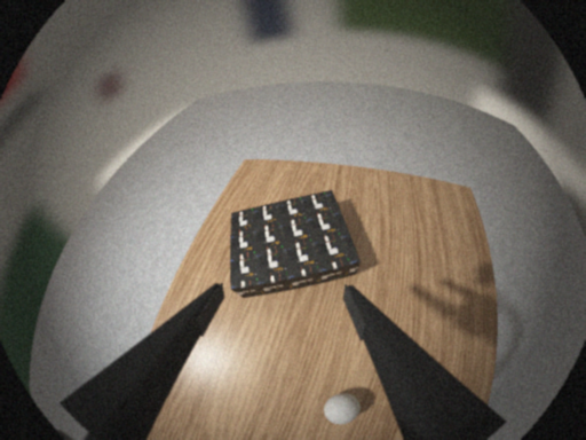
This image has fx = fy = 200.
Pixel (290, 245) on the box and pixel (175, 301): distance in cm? Approximately 30.8 centimetres.
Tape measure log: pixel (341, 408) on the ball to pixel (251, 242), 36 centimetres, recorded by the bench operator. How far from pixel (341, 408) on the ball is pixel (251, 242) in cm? It's 36 centimetres, as stated.
